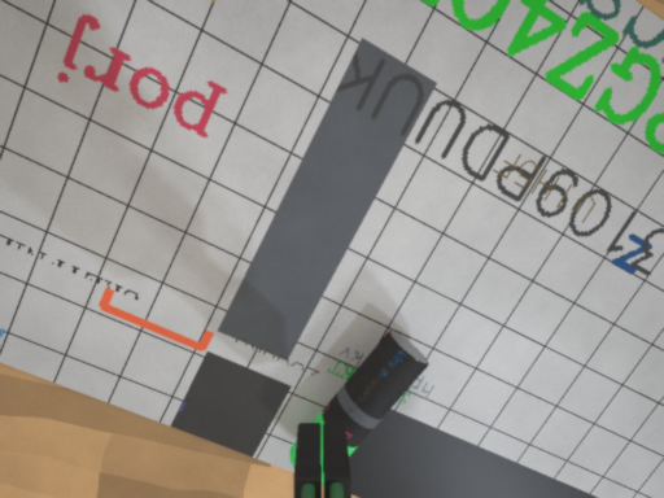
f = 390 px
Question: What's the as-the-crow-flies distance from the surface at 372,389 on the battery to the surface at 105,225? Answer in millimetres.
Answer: 124 mm

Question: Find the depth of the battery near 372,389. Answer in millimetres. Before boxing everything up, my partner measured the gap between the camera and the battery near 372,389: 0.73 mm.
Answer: That 0.73 mm doesn't fit this picture. I'd estimate 157 mm.

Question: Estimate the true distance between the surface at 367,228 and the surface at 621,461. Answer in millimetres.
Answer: 180 mm

